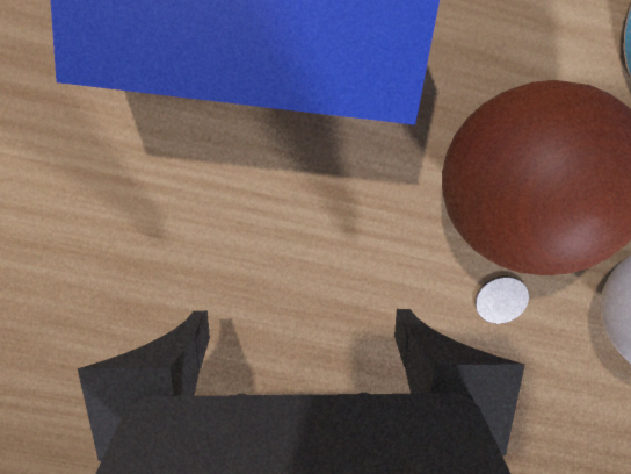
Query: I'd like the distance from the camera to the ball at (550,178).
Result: The ball at (550,178) sits about 128 mm away.
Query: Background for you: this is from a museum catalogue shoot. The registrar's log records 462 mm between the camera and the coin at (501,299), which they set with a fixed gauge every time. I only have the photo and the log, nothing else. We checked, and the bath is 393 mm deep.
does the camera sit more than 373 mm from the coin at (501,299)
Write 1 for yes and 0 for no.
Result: 1
